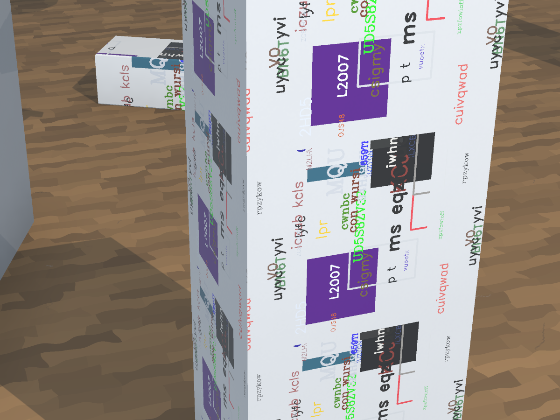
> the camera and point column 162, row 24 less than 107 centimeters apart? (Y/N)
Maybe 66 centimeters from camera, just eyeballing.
Y.
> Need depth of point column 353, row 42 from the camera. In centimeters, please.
27 centimeters.
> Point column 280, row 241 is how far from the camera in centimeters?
28 centimeters.
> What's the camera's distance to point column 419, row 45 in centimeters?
27 centimeters.
